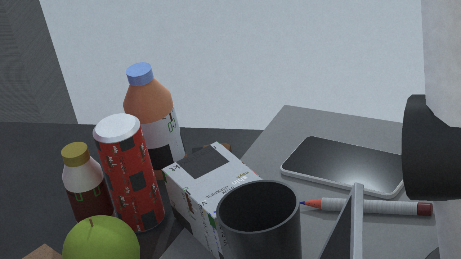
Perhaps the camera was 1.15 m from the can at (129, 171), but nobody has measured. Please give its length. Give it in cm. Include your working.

Distance from the camera ≈ 135.7 cm
Endpoints: (112, 114), (147, 230)
Size in the image = √((147 − 112)² + (230 − 114)²) = 121 px
Focal length ≈ 1220 px
Actual size = distance from the camera × size in the image / focal length = 135.7 × 121 / 1220 = 13.5 cm
